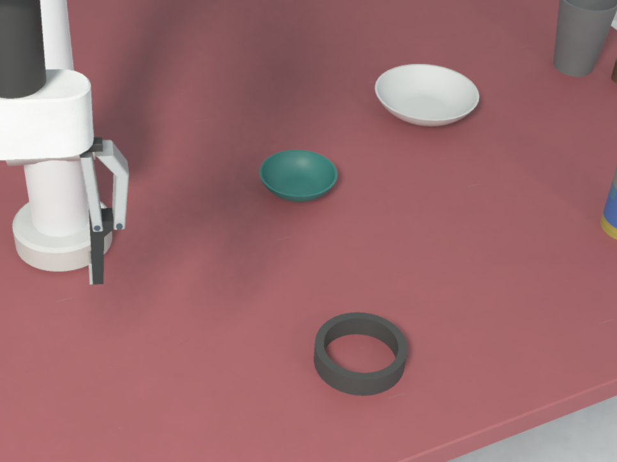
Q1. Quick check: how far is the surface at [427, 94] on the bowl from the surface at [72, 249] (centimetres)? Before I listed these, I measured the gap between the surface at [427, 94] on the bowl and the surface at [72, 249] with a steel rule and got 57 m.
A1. Roughly 57.4 cm. The 57 m figure must have the wrong number or unit.

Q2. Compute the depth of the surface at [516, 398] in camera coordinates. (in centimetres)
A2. The camera is 104.5 cm from the surface at [516, 398].

